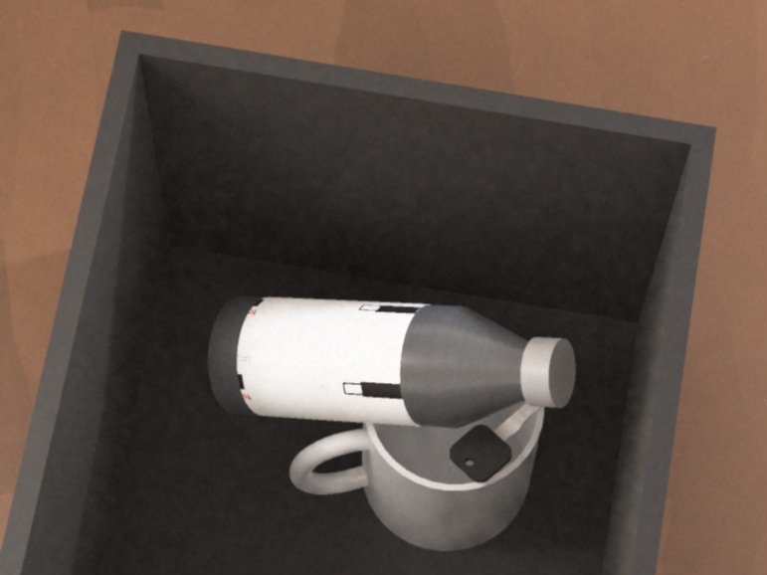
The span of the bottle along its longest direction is 6.6 inches.
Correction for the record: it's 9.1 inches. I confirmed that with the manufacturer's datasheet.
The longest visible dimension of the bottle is 9.1 inches.
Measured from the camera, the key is 65 inches away.
